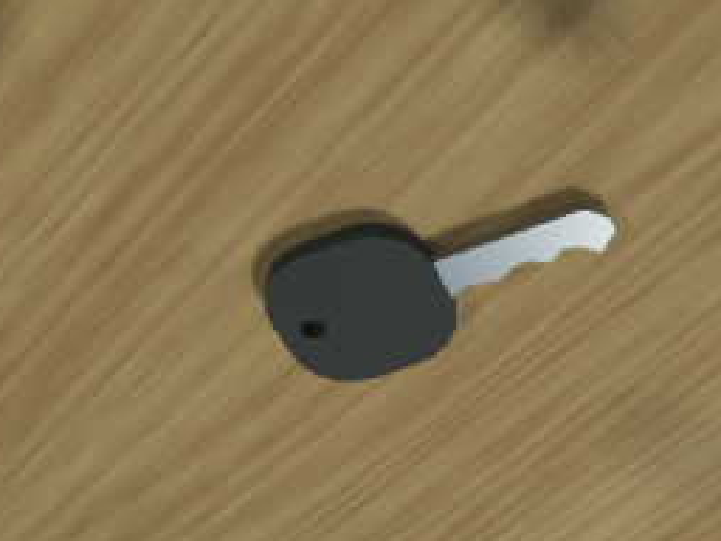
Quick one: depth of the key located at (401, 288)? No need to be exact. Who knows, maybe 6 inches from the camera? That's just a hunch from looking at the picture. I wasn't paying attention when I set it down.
The camera is 7 inches from the key located at (401, 288).
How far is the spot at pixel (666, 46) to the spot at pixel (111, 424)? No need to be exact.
Around 4 inches.
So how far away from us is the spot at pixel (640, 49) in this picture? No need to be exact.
Somewhere near 6 inches.
